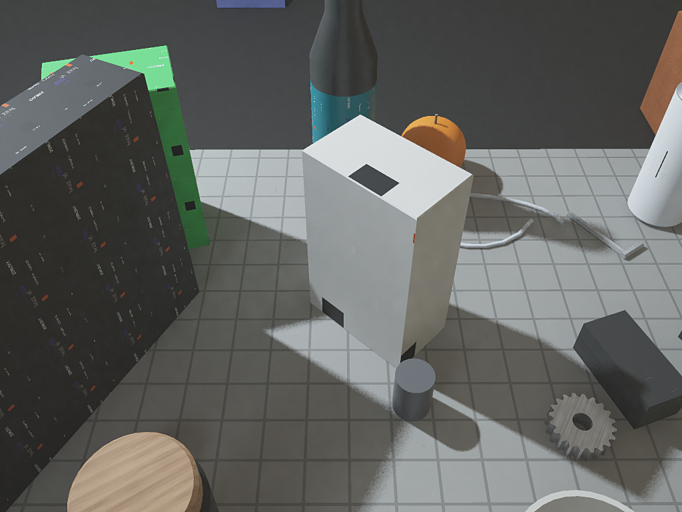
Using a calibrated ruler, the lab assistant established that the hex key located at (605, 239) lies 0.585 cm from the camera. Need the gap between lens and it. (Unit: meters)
About 0.585 m, going by the photo. Is 0.585 cm a typo?
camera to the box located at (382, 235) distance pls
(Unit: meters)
Approx. 0.41 m
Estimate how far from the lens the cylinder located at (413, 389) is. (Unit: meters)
Approx. 0.437 m
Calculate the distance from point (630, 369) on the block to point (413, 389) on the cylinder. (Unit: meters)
Approx. 0.161 m
